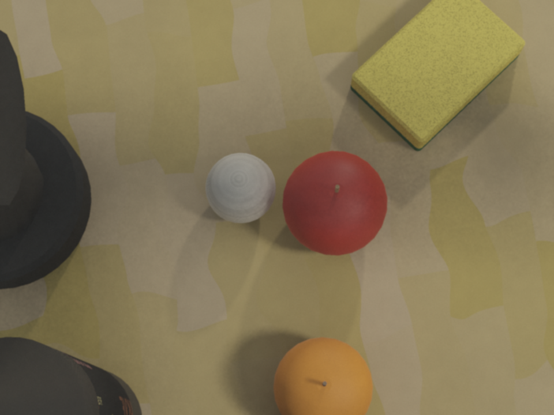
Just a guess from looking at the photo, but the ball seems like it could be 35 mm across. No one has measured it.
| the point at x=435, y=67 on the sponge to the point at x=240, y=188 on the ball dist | 165 mm |
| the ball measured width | 47 mm |
